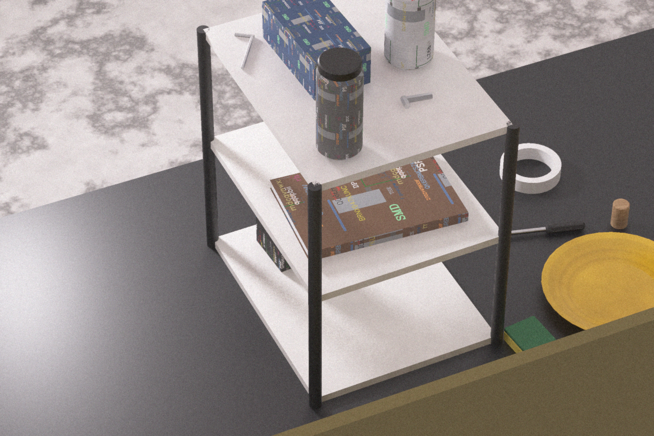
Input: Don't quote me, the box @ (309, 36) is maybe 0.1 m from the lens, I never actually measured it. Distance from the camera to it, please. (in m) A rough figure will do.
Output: 3 m
